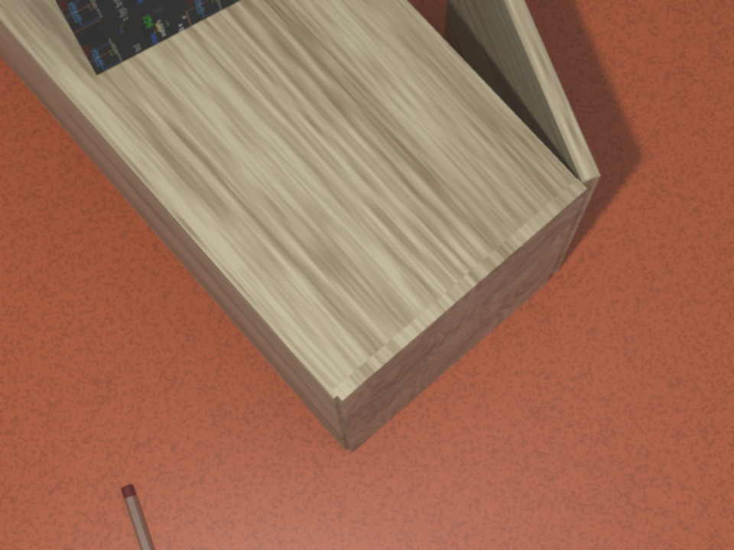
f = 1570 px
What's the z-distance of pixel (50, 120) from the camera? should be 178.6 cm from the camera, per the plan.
142.1 cm
